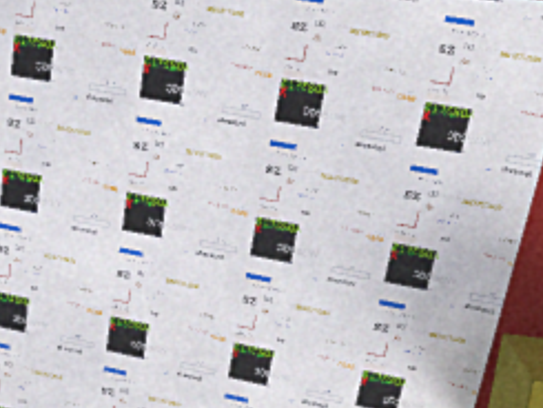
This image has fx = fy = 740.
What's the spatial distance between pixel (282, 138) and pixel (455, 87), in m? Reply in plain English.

It comes to 0.062 m.

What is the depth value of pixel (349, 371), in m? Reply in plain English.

Roughly 0.288 m.

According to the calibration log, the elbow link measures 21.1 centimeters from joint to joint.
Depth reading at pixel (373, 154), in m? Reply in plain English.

Its depth is about 0.275 m.

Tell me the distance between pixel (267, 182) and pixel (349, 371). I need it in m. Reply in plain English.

Around 0.08 m, point to point.

